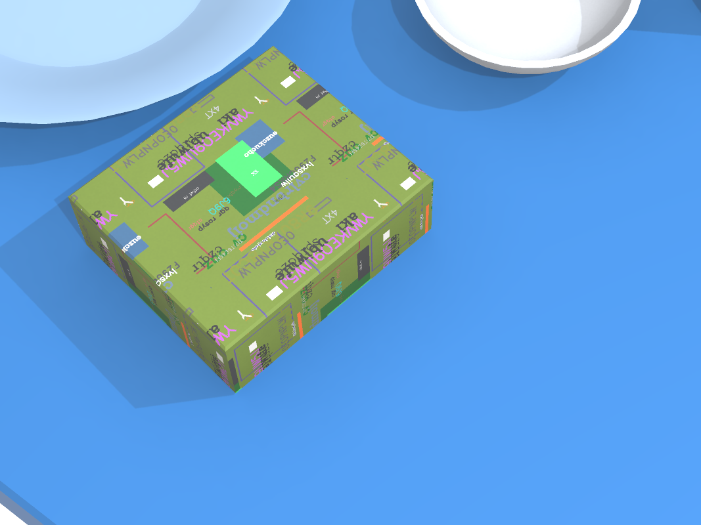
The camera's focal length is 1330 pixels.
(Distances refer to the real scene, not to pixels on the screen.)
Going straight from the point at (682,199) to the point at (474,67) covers 87 millimeters.
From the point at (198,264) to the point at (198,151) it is 41 millimeters.
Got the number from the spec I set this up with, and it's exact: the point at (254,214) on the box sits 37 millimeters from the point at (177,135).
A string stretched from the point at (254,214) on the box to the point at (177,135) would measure 37 millimeters.
